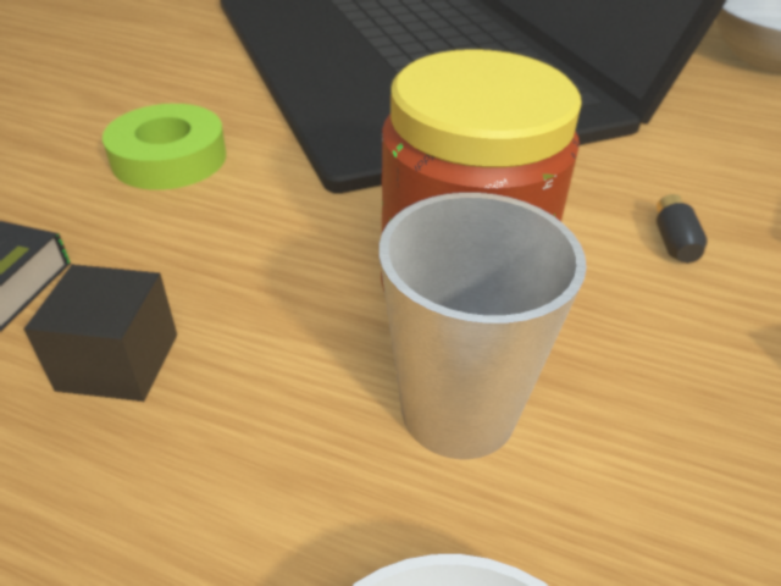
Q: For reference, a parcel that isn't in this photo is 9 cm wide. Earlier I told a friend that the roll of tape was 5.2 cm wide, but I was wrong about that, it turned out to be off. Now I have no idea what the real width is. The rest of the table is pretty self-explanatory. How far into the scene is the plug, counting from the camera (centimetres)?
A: ~33.3 cm
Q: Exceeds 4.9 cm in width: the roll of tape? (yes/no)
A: yes
